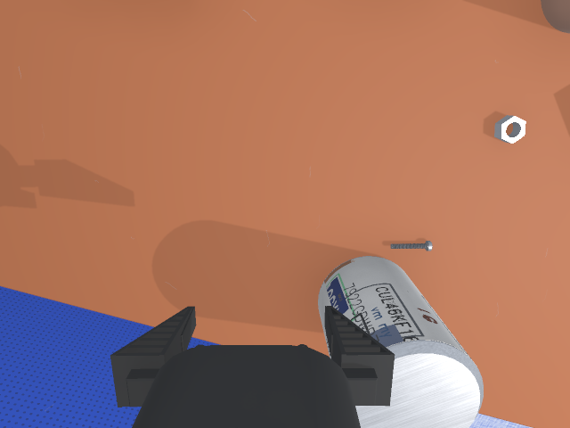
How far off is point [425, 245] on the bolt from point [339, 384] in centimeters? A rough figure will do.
Roughly 19 centimetres.
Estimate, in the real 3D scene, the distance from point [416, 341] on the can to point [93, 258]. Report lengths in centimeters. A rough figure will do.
Around 23 centimetres, point to point.
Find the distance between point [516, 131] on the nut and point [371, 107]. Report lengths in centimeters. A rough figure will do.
The distance is about 10 centimetres.
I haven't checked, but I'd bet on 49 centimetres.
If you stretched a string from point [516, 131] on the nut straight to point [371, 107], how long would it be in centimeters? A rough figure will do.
~10 centimetres
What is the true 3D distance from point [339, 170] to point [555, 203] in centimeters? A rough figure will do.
Straight line: 16 centimetres.
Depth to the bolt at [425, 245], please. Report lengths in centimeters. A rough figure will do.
Its depth is about 28 centimetres.
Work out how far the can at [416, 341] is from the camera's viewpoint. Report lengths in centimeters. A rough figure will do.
Somewhere near 18 centimetres.
